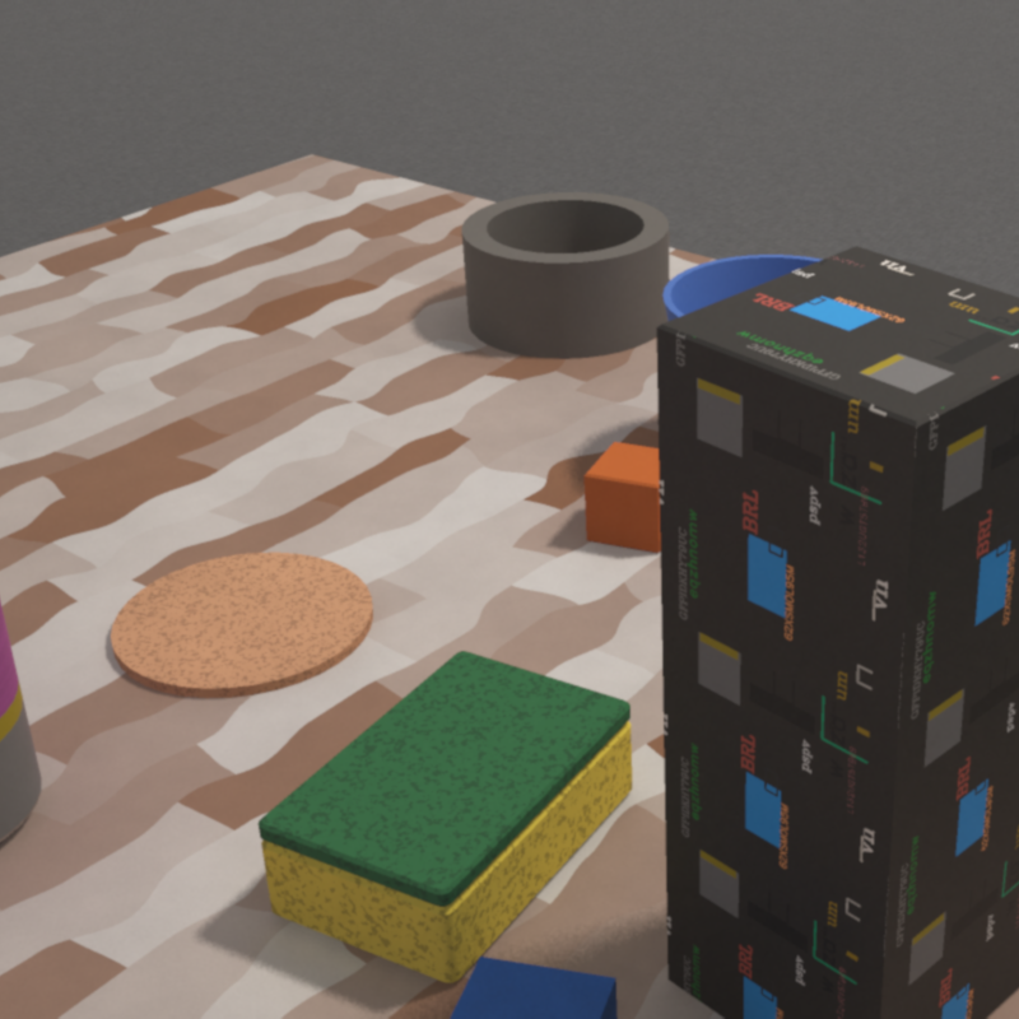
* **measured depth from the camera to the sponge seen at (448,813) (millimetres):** 481
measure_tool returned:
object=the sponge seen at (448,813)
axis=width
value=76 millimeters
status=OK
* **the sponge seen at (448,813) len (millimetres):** 110
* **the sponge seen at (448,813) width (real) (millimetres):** 76
